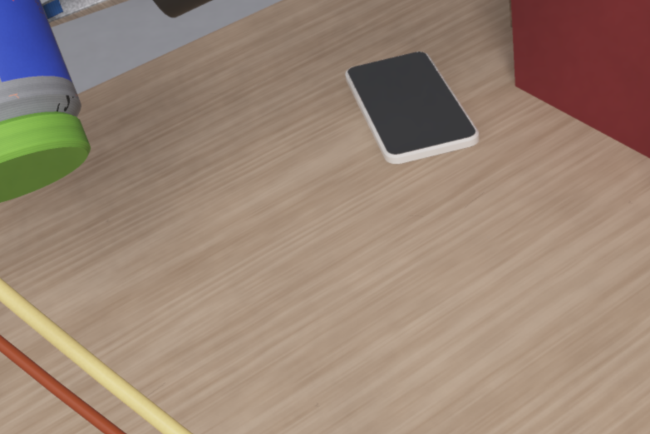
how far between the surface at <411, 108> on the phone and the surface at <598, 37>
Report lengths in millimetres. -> 150 mm.
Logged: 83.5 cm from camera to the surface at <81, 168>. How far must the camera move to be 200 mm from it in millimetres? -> 635 mm.
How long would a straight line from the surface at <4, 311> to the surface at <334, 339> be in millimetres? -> 222 mm.
